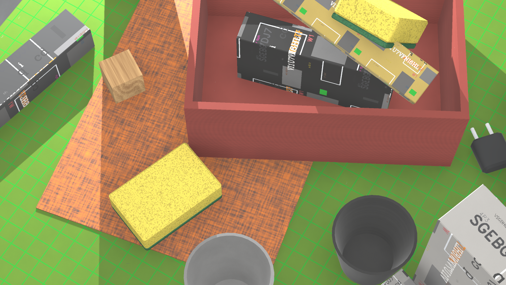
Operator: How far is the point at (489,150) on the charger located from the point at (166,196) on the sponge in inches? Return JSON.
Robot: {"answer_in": 14.6}
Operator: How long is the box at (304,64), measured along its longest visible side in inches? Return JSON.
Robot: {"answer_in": 6.8}
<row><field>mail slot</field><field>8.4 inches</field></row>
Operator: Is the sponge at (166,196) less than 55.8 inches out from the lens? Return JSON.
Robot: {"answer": true}
